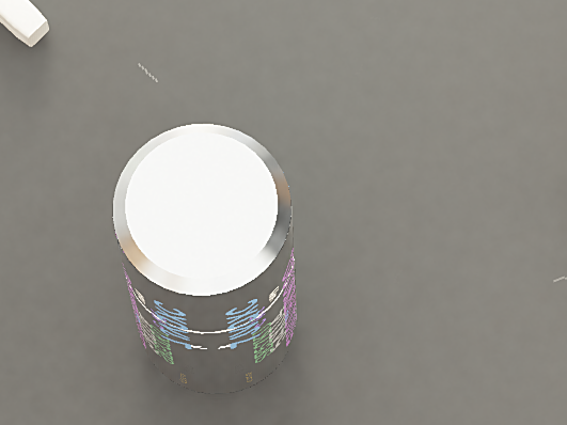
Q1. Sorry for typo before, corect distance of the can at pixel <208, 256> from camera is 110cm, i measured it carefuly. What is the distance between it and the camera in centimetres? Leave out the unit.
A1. 110

